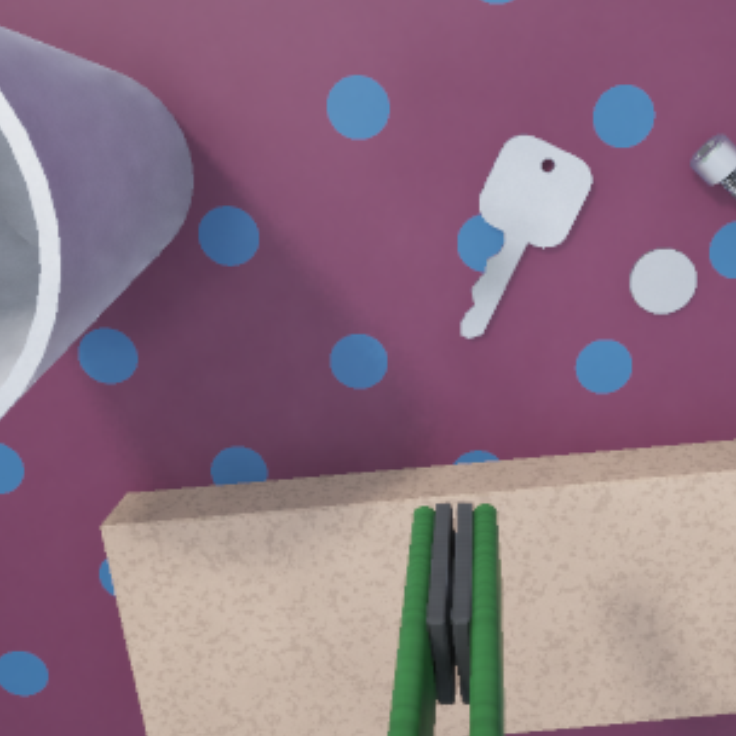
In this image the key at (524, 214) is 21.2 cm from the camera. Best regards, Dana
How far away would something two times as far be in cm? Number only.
42.4
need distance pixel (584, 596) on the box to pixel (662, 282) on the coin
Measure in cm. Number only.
9.6
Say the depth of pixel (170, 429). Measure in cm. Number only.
24.9
